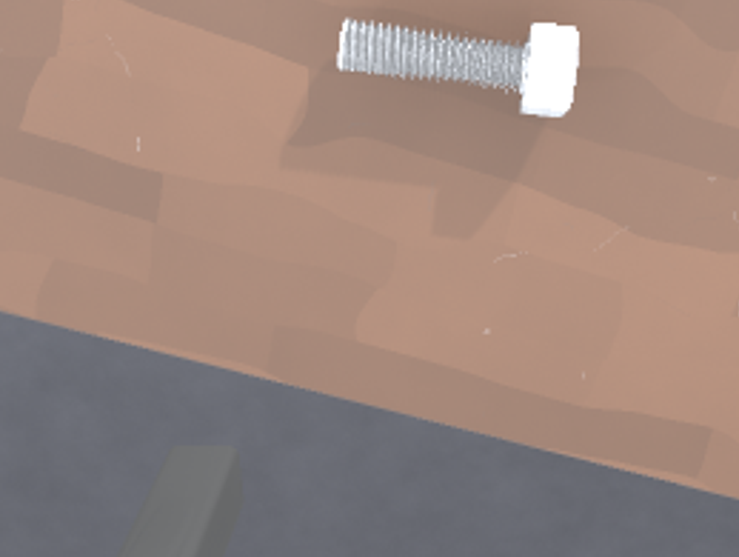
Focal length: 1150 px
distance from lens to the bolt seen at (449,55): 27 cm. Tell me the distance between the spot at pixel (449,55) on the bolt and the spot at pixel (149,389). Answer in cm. 118 cm.
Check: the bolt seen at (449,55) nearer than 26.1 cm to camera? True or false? False.
